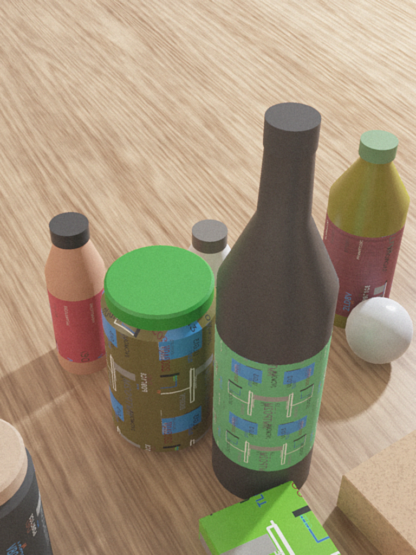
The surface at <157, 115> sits 101 centimeters from the camera.
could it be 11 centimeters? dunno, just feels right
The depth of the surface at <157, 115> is 101 centimeters.
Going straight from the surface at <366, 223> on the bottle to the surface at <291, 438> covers 20 centimeters.
